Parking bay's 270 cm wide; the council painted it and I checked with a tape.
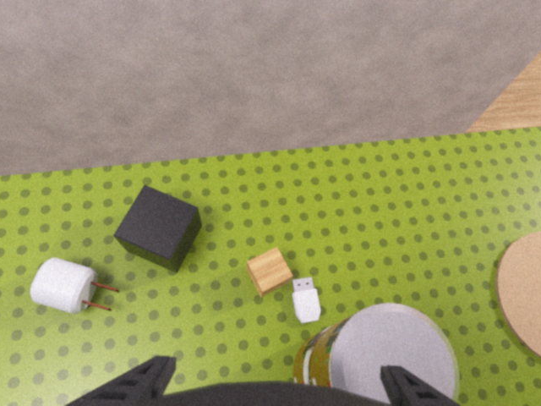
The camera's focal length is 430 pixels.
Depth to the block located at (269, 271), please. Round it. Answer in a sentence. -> It's about 29 cm away.
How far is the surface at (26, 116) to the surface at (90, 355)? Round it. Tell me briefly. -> 67 cm
